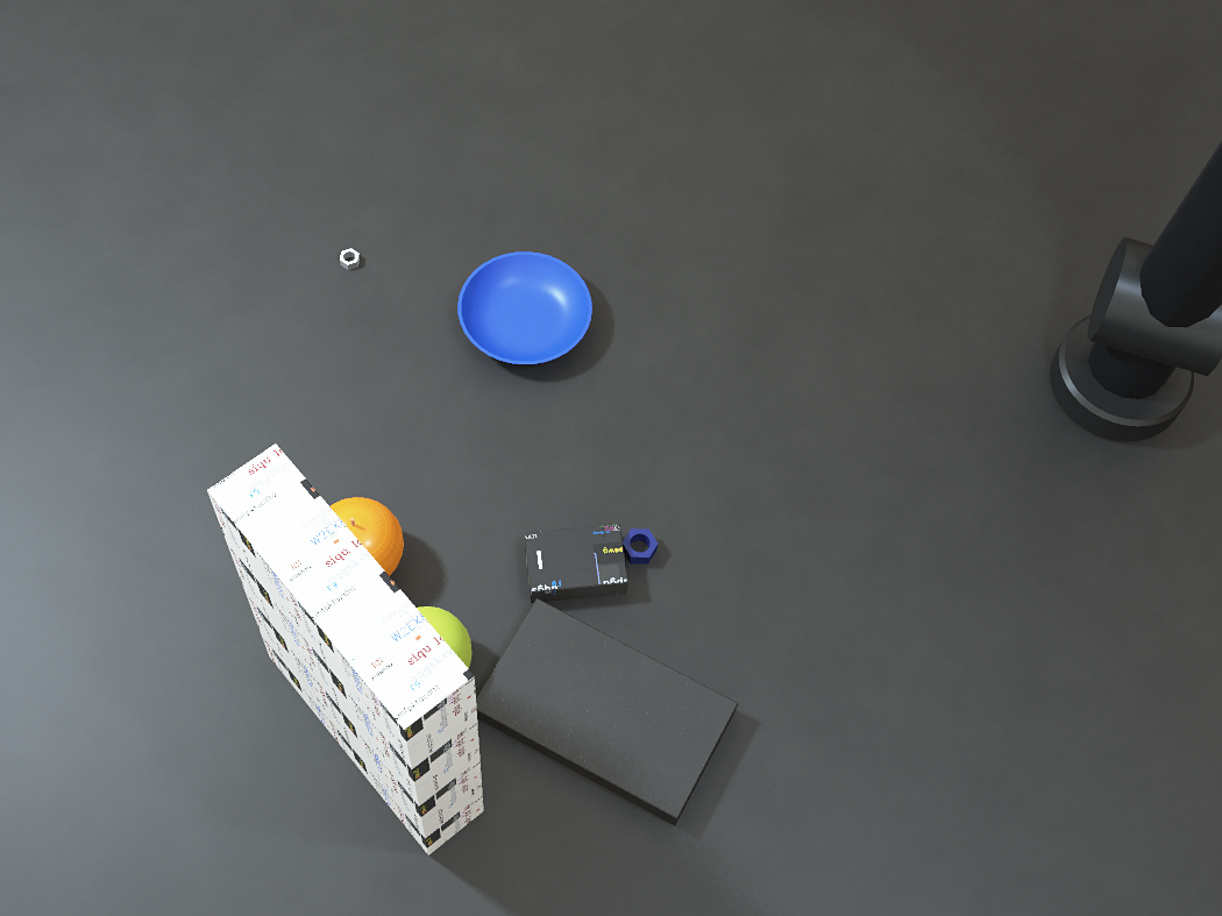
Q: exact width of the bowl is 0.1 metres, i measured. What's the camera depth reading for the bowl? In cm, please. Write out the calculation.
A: Physical span ≈ 10.0 cm (given)
Endpoints: (457, 307), (591, 307)
Apparent span = 591 - 457 = 134 px
Focal length ≈ 1630 px
Depth = focal length * physical span / apparent span = 1630 * 10.0 / 134 = 121.6 cm
